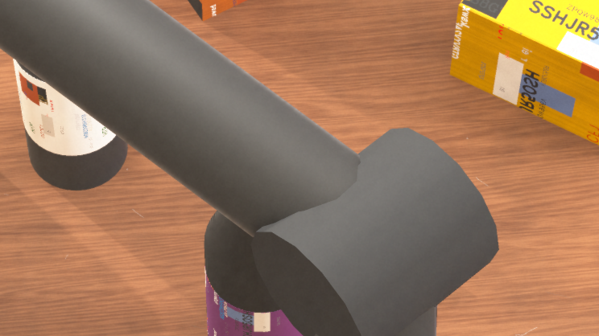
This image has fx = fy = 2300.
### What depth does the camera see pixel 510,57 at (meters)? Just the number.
1.37

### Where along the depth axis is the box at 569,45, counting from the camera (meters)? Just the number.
1.341

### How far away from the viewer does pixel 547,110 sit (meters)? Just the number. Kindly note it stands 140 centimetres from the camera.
1.4

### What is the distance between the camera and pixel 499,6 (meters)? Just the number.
1.362

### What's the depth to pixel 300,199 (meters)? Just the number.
0.868

